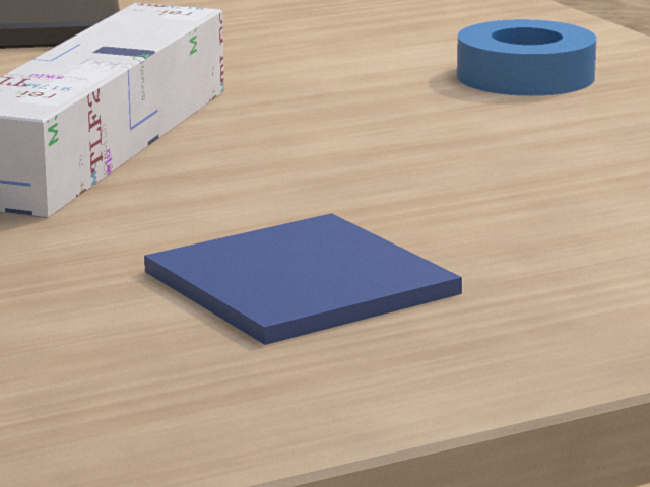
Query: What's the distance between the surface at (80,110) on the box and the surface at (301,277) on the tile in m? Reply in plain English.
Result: I get 0.136 m.
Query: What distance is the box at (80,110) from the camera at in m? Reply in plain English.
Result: That's 0.756 m.
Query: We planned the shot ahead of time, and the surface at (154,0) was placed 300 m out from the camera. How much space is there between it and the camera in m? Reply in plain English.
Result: Roughly 1.061 m. The 300 m figure must have the wrong number or unit.
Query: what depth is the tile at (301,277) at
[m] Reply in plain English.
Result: About 0.667 m from the camera.
